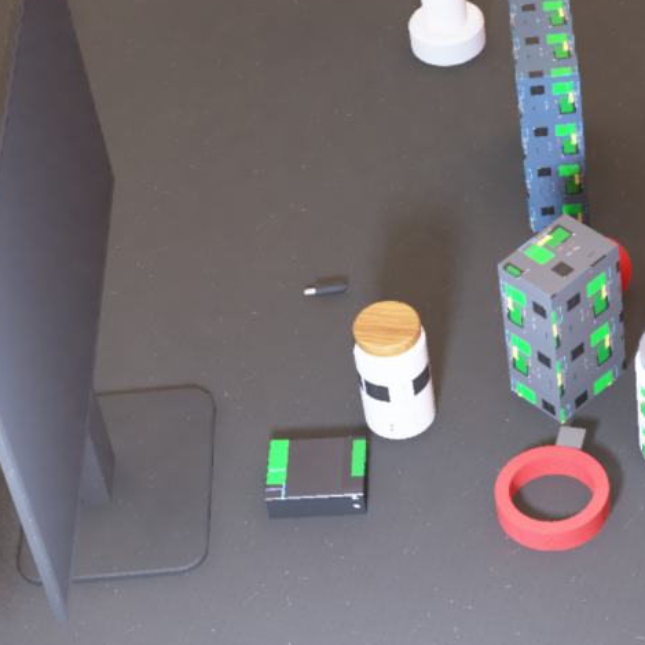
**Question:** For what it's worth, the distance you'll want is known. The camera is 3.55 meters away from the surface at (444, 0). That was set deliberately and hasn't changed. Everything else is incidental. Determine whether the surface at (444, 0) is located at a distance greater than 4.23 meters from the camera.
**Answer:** no

